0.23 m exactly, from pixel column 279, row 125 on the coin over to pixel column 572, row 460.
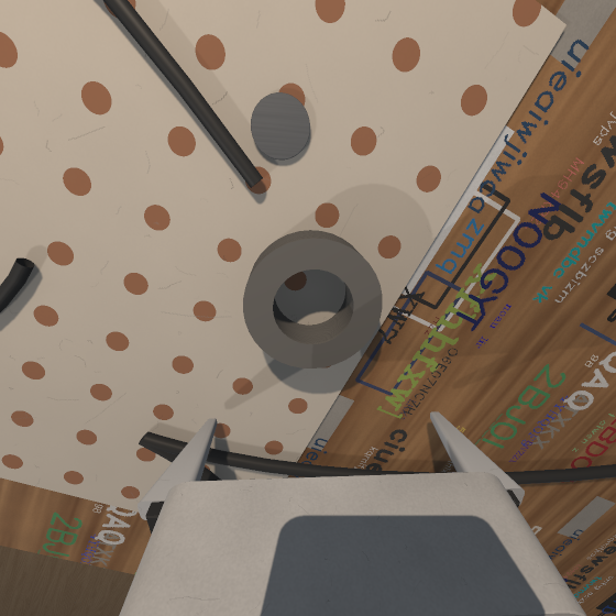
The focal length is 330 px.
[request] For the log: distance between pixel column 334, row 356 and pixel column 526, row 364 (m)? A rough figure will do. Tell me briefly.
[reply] It comes to 0.1 m.
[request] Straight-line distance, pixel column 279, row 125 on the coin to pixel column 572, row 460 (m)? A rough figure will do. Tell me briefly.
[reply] I get 0.23 m.
